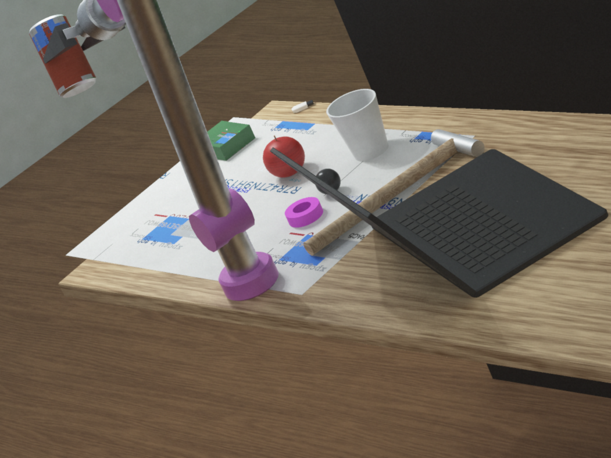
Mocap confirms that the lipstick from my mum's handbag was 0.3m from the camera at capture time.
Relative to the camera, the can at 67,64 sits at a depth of 3.2m.
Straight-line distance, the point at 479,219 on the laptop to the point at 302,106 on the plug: 0.7m.
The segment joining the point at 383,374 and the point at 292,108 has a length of 1m.
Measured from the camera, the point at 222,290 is 3.1m away.
